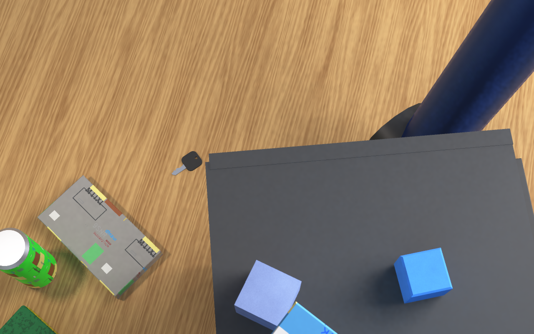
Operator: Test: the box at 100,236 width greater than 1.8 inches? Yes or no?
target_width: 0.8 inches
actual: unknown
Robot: Yes.
